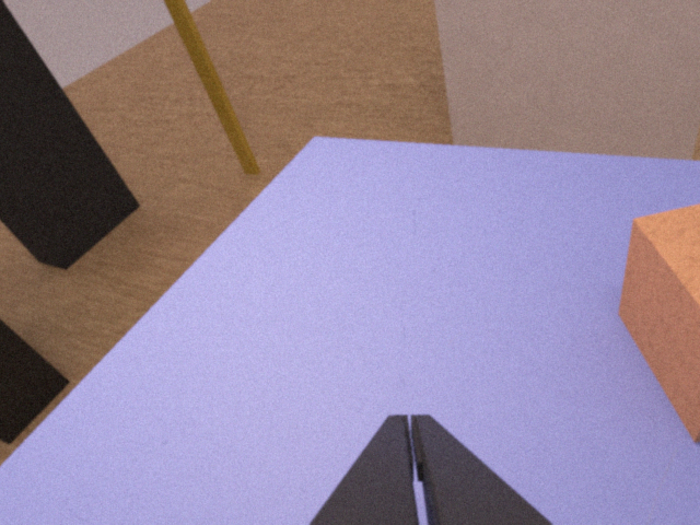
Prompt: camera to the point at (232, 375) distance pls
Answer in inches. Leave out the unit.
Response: 12.1

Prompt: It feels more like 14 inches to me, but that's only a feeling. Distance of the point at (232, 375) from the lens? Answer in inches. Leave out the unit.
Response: 12.1

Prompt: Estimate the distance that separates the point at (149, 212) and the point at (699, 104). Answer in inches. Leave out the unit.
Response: 85.2

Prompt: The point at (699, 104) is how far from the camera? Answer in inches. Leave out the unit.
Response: 55.1

